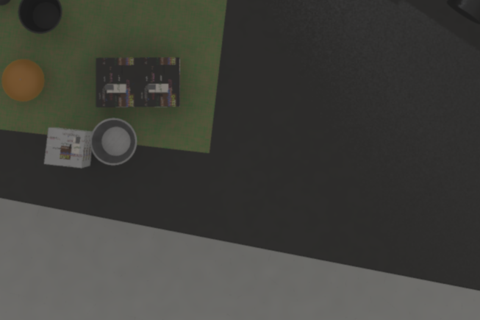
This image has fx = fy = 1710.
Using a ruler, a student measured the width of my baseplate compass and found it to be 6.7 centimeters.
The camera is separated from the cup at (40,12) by 318 centimeters.
